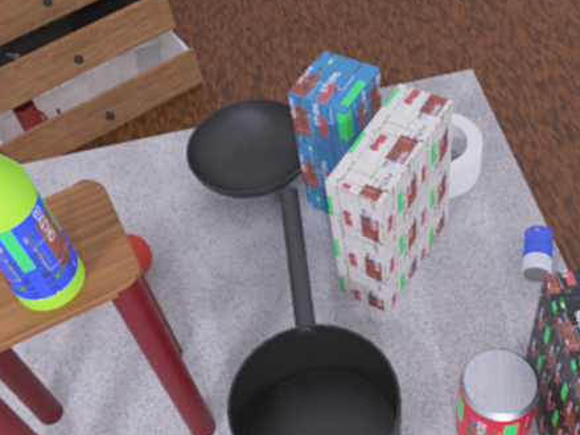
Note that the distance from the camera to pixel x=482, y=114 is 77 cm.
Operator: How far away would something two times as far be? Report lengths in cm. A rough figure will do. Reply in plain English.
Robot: That comes to 154 cm.
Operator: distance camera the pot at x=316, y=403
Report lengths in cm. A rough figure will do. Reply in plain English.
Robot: Depth: 60 cm.
